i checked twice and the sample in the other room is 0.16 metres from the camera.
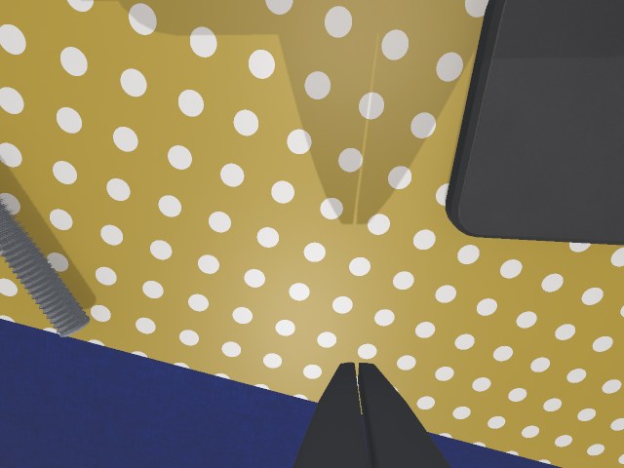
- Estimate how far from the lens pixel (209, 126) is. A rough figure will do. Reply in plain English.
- The camera is 0.1 metres from pixel (209, 126).
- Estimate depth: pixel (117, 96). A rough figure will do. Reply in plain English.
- 0.1 metres from the camera.
